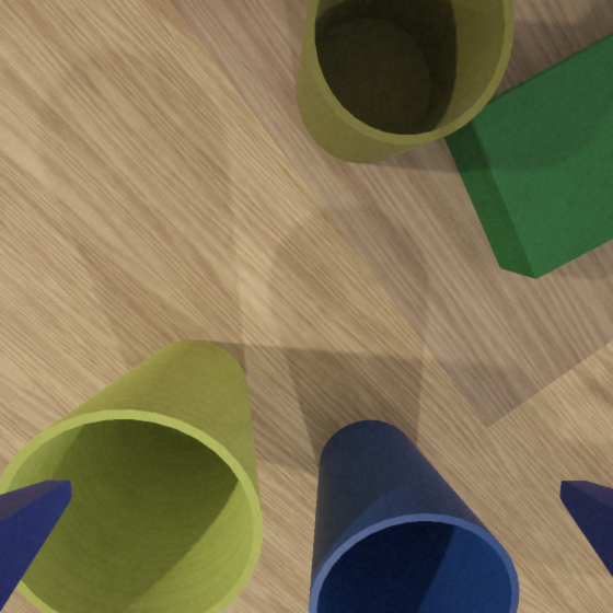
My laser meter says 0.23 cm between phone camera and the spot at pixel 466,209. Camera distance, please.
Roughly 0.233 m. The 0.23 cm figure must have the wrong number or unit.
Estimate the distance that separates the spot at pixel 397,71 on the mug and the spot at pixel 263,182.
0.081 m.
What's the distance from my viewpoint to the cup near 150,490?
0.206 m.
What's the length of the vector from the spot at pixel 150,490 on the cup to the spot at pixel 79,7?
0.219 m.
